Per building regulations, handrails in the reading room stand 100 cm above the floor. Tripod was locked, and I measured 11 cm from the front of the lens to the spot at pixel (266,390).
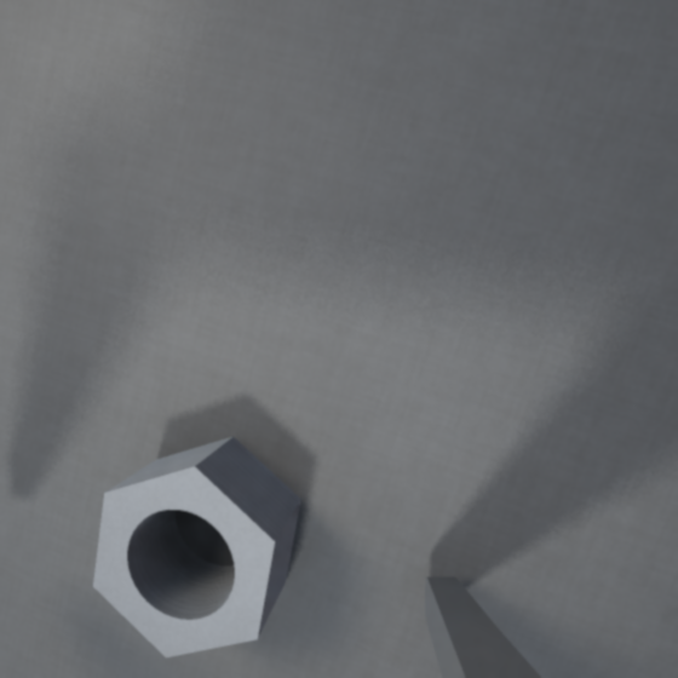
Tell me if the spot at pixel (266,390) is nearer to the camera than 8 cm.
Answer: no
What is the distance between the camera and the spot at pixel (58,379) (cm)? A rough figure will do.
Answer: approx. 12 cm
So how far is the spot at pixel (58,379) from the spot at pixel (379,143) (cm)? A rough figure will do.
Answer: approx. 9 cm
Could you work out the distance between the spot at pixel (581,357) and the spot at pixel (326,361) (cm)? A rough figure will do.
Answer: approx. 5 cm
